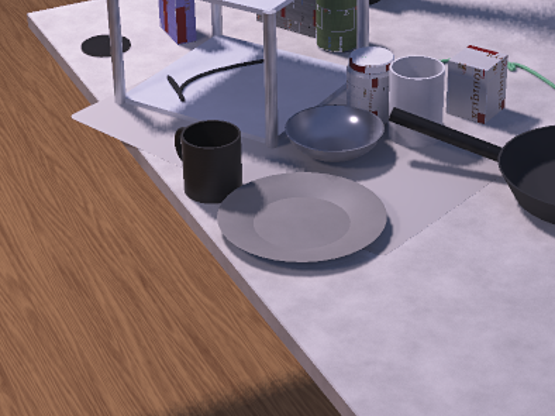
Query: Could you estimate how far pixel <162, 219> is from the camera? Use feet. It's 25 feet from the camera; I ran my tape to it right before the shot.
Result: 25
